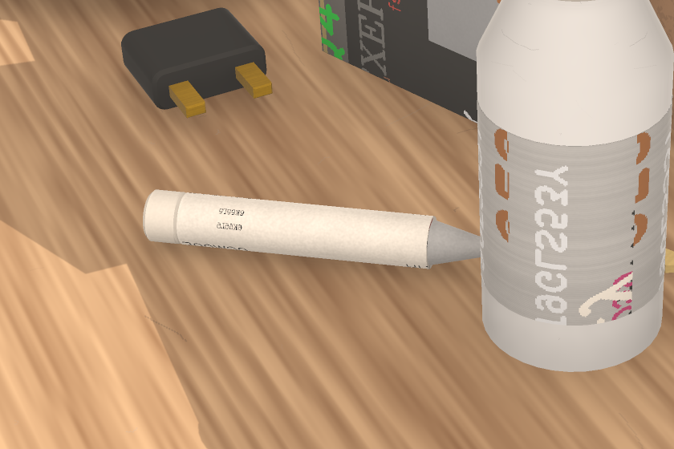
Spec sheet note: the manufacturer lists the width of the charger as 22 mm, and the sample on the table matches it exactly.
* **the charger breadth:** 22 mm
